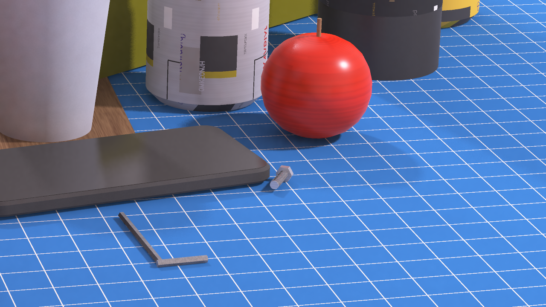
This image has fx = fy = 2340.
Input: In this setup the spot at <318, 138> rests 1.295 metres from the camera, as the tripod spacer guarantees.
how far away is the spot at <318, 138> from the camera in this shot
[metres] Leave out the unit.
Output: 1.295
